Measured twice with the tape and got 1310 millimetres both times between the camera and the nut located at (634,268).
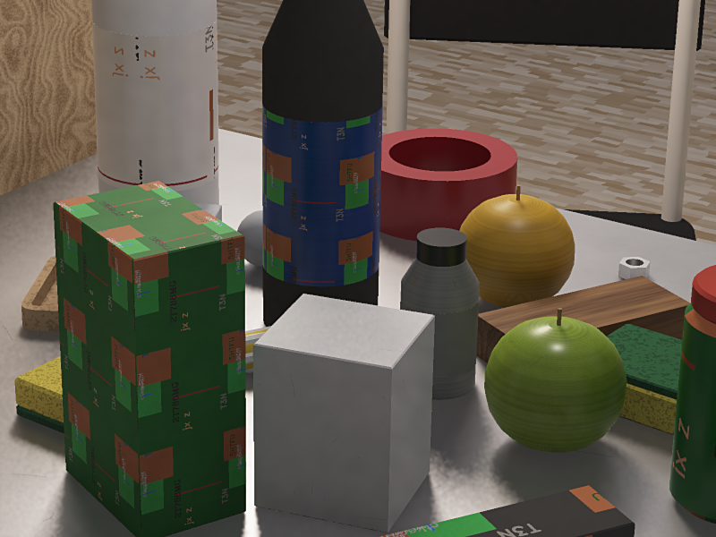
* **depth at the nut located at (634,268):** 1310 millimetres
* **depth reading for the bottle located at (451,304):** 1126 millimetres
